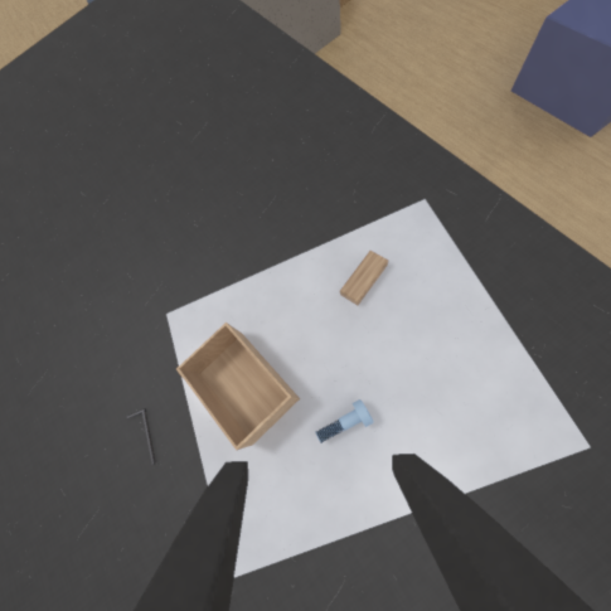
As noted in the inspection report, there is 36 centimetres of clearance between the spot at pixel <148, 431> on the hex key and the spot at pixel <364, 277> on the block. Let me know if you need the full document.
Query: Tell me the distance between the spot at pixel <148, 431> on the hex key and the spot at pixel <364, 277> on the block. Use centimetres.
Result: 36 centimetres
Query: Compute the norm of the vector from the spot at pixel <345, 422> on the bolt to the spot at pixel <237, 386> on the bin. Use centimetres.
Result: roughly 15 centimetres
